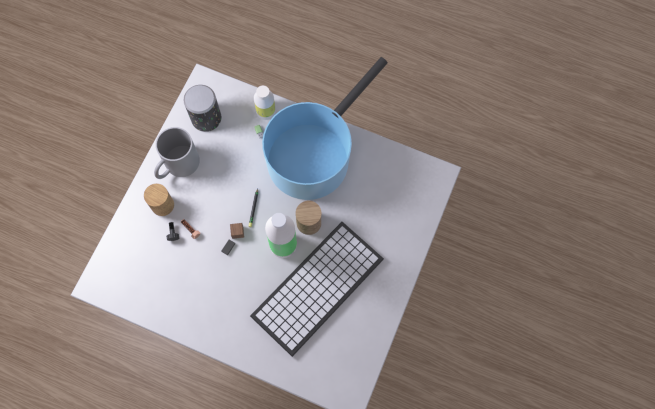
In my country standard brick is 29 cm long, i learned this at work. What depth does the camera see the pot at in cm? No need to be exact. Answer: 174 cm
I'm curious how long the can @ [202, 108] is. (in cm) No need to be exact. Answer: 12 cm
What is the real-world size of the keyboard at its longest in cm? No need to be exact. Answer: 30 cm
